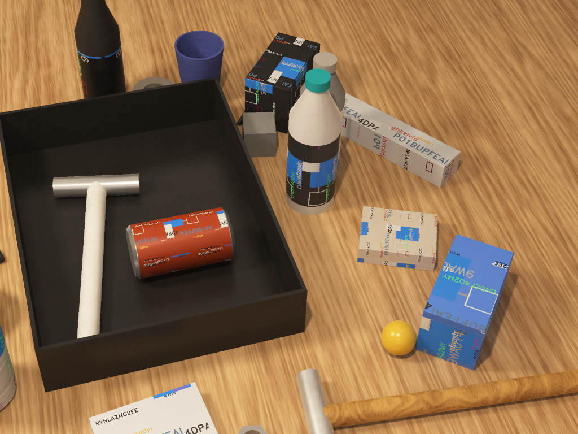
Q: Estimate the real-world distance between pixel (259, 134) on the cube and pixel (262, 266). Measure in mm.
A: 207 mm
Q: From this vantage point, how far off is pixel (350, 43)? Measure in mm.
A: 1537 mm
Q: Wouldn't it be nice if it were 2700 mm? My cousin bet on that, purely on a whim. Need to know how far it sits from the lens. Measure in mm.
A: 1537 mm
